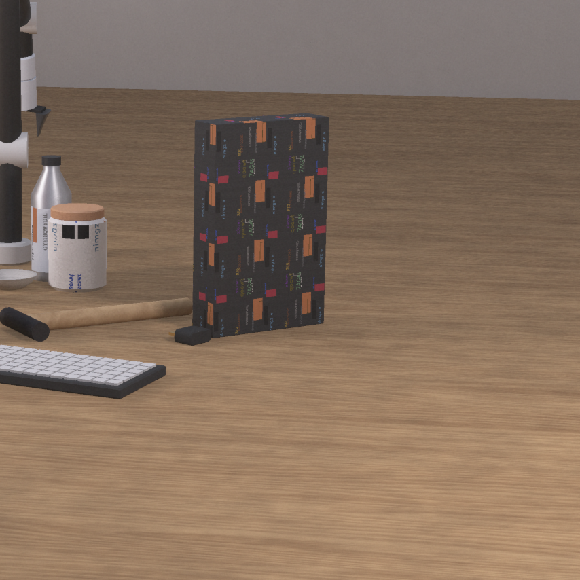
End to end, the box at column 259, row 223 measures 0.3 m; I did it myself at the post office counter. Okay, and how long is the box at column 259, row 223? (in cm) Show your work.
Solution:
True span ≈ 30.0 cm (your figure)
So the length is 30.0 cm.
